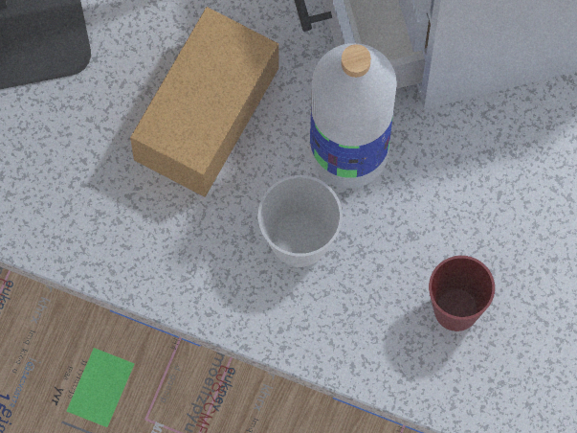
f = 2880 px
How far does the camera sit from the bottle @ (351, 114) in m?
2.97 meters

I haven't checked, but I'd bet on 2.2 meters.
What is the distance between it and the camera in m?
2.97 meters

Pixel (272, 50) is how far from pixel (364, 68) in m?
0.26 meters

